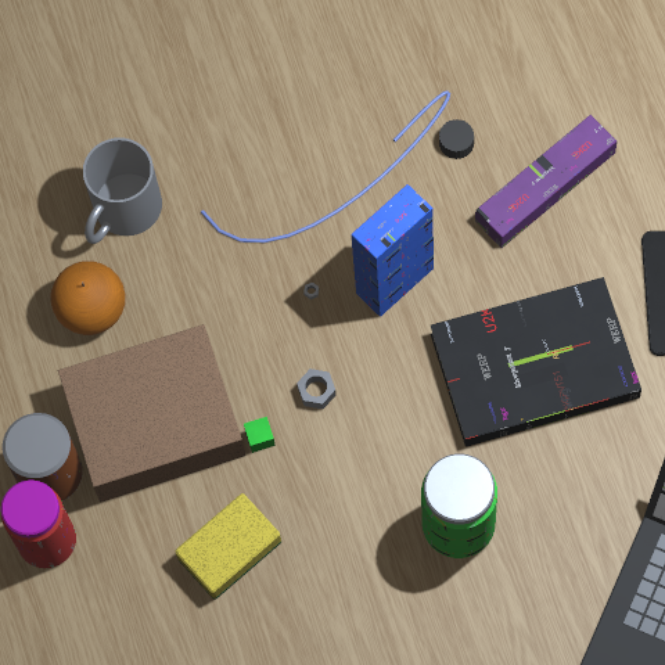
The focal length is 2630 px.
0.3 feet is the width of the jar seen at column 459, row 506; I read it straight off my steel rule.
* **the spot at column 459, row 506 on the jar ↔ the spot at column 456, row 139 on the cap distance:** 1.9 feet
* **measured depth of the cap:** 11.5 feet
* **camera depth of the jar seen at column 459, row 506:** 10.5 feet
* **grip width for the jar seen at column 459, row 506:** 0.3 feet
